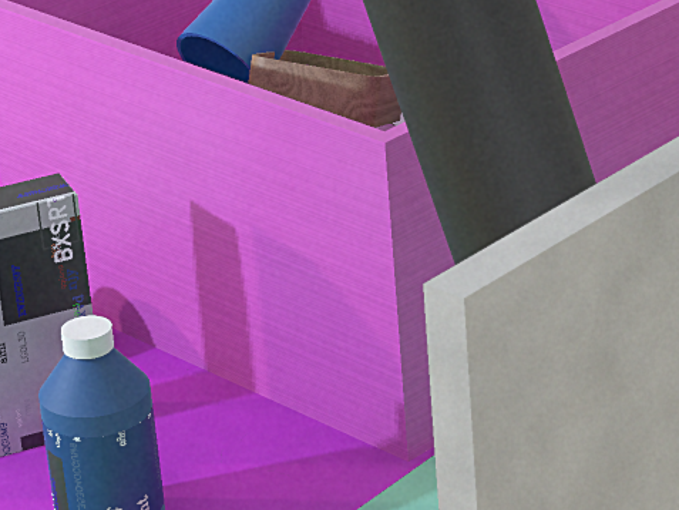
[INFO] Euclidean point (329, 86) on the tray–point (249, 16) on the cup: 0.1 m
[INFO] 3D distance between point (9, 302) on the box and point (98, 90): 0.2 m
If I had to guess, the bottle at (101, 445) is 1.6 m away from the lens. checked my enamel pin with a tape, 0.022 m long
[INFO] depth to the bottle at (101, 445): 1.7 m
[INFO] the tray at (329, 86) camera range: 1.8 m
